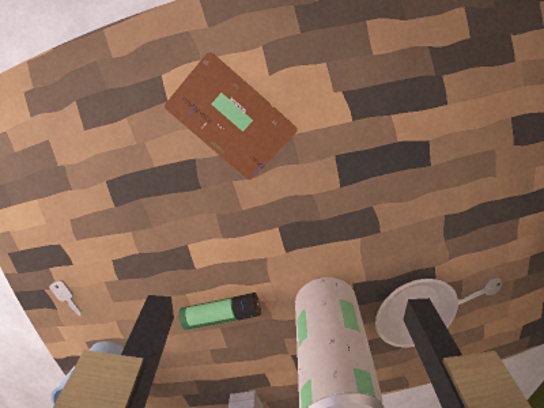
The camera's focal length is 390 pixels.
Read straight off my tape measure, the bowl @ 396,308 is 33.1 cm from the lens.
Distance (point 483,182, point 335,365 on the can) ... 19 cm
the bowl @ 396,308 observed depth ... 33.1 cm
